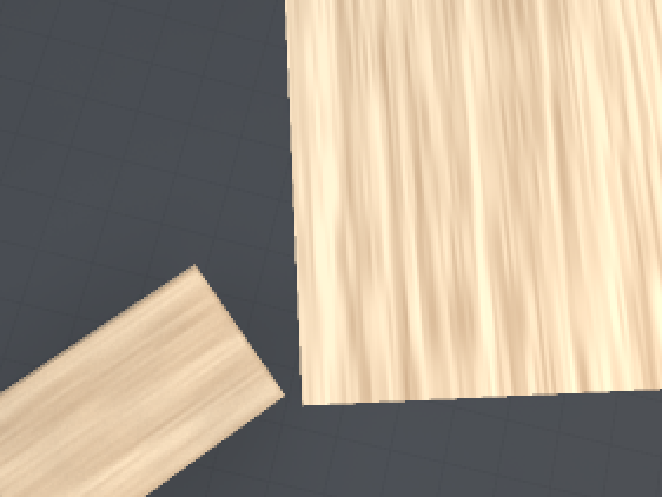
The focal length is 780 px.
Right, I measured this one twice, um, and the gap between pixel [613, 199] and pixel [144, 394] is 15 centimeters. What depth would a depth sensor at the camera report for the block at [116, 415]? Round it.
The camera is 17 centimeters from the block at [116, 415].

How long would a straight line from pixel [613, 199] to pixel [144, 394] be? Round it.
From what you told me, 15 centimeters.

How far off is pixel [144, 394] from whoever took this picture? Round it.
Depth: 17 centimeters.

